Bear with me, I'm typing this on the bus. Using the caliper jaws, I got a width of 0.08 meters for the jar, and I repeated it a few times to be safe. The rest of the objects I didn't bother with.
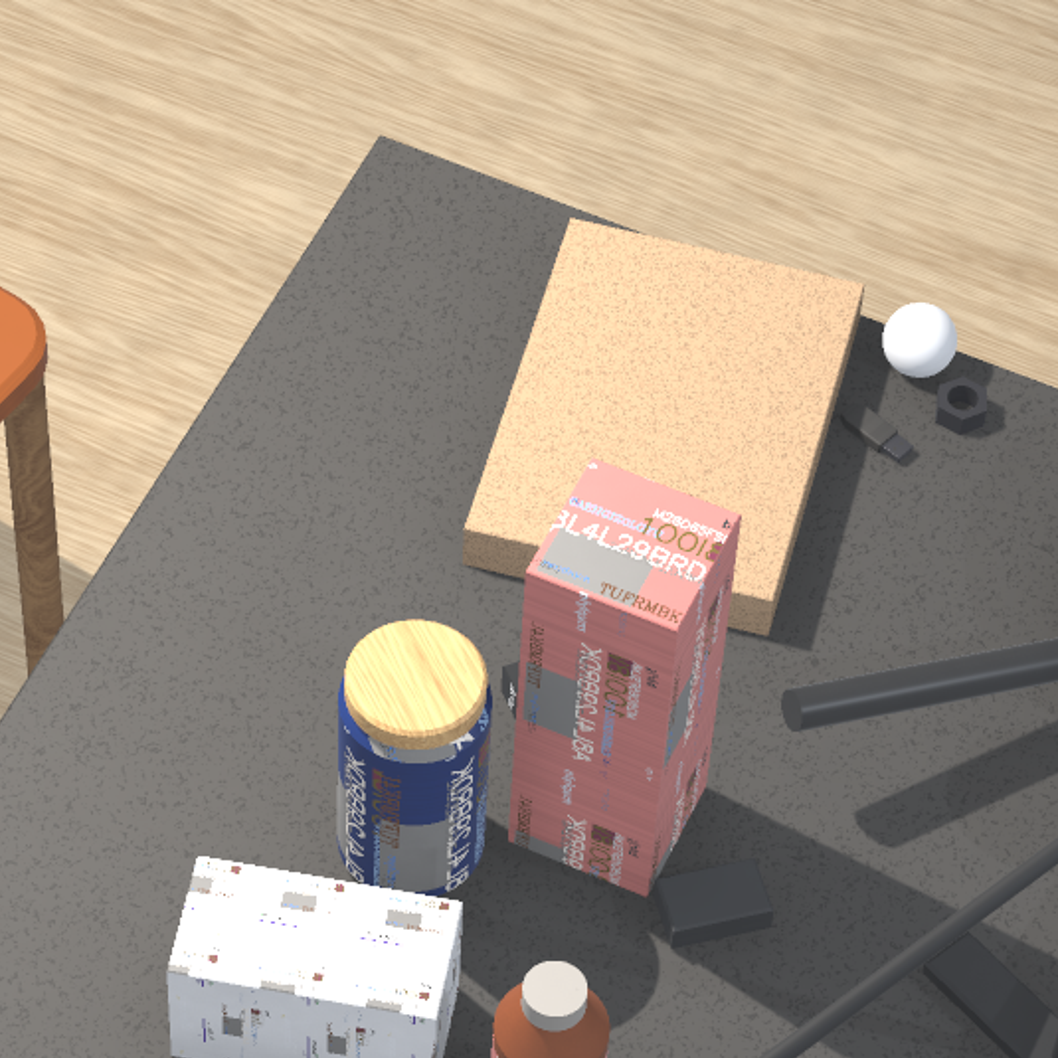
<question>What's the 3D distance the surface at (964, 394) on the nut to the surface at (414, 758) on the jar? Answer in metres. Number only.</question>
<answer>0.52</answer>
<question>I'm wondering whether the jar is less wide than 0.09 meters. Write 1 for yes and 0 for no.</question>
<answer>1</answer>
